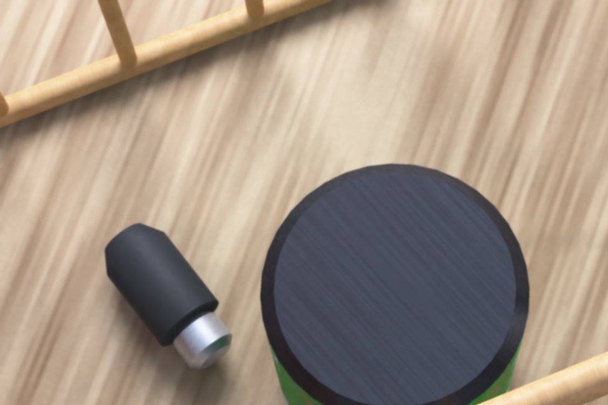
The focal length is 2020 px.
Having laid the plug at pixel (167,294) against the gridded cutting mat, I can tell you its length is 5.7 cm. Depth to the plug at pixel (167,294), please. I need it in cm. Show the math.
True size = 5.7 cm (given)
Opposite edges: (119, 232), (218, 360)
Size in the image = sqrt((218 - 119)^2 + (360 - 232)^2) = 162 px
Depth = focal length * true size / size in the image = 2020 * 5.7 / 162 = 71.1 cm
